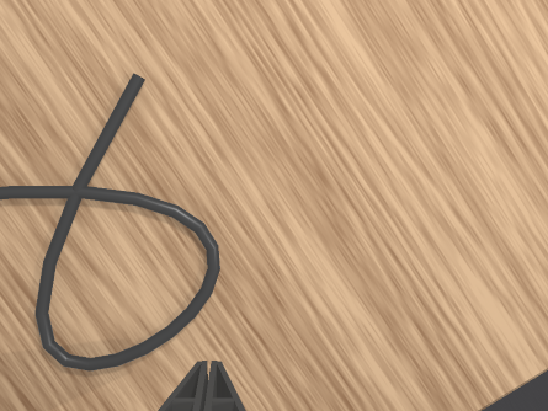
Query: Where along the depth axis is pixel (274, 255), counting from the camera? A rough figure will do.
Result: 20 centimetres
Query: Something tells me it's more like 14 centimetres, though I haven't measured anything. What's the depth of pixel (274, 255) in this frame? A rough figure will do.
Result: 20 centimetres
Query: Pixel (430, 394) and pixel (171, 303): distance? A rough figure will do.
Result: 9 centimetres
